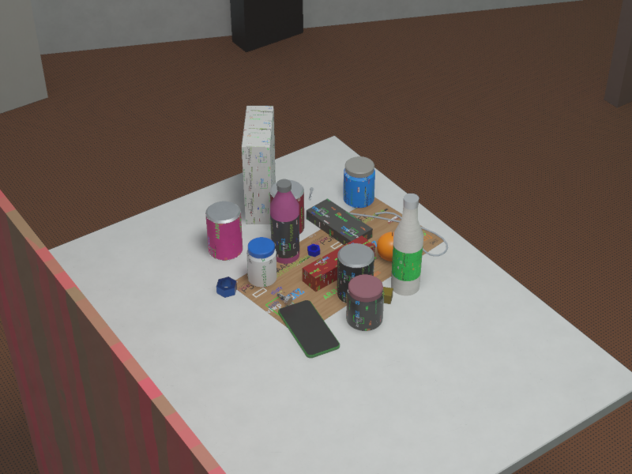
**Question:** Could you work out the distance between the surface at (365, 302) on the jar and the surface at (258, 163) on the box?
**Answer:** 1.4 feet

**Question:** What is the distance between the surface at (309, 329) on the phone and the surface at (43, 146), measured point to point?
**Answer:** 7.7 feet

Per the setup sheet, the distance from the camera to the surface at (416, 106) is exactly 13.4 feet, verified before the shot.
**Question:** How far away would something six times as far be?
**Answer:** 80.4 feet

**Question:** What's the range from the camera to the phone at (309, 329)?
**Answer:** 6.6 feet

